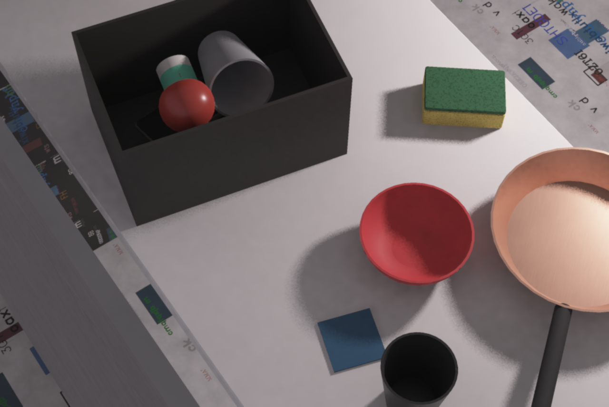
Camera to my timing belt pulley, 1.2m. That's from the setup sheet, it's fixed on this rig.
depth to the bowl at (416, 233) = 1.48m.
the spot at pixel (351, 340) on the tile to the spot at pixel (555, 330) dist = 0.25m.
